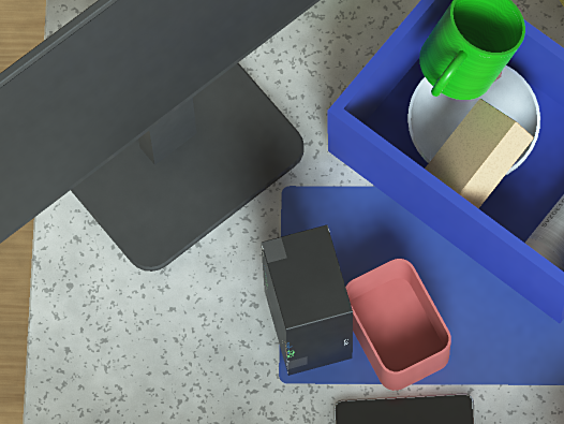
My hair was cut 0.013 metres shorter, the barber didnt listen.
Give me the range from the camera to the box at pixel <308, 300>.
3.2 metres

